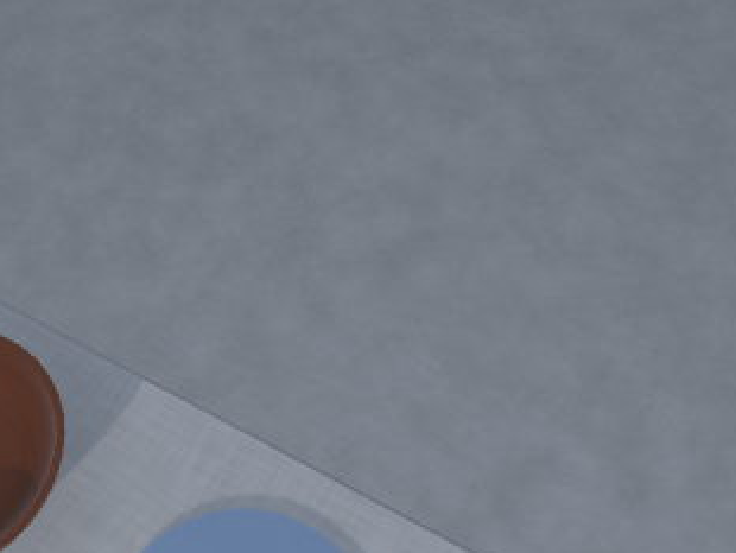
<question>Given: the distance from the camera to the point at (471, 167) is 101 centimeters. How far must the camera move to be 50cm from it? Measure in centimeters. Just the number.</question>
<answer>51</answer>
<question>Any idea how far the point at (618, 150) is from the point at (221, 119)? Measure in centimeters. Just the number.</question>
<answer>42.2</answer>
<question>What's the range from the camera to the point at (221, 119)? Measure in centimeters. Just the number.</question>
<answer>102.8</answer>
